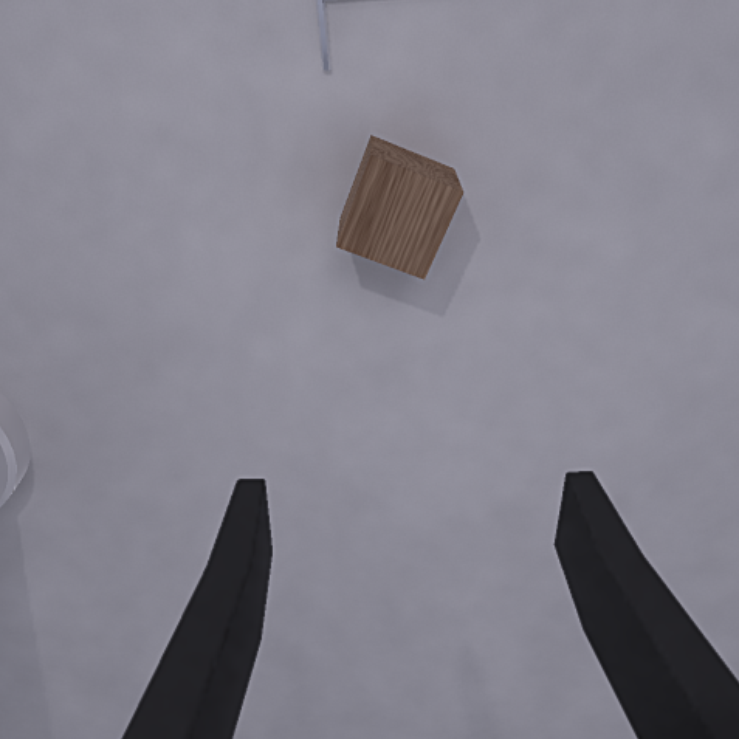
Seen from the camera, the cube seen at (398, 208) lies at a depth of 28.5 centimetres.
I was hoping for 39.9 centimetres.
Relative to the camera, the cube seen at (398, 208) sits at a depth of 28.5 centimetres.
